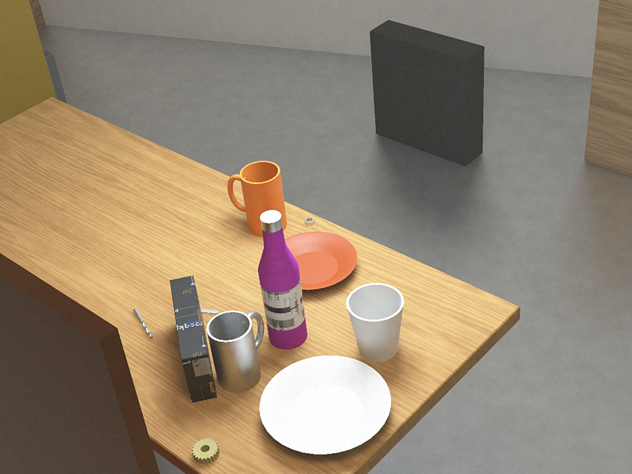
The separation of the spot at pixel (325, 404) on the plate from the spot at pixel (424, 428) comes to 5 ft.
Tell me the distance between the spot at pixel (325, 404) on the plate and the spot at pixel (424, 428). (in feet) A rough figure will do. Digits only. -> 5
